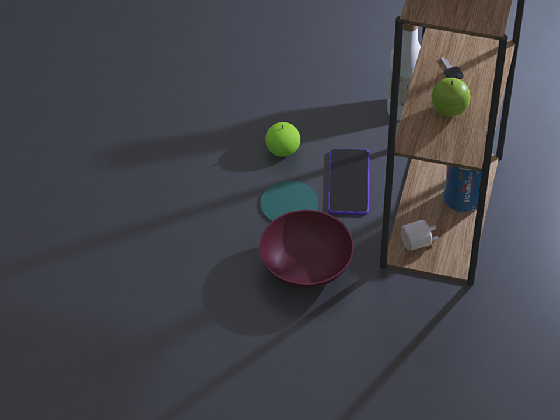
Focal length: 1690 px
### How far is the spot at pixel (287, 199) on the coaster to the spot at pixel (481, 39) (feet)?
1.5 feet.

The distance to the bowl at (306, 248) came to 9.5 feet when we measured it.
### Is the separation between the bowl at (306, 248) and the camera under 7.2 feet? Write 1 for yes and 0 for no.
0

